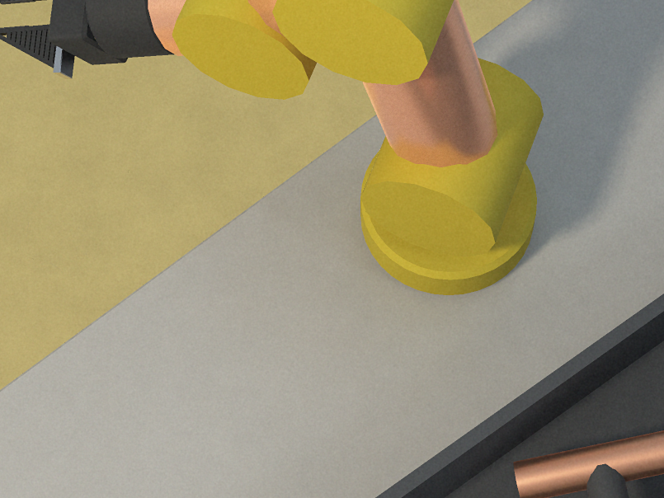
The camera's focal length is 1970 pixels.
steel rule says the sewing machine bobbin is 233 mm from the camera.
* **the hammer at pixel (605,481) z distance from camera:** 1240 mm.
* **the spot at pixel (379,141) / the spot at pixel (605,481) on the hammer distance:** 319 mm.
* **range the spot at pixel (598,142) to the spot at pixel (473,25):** 952 mm.
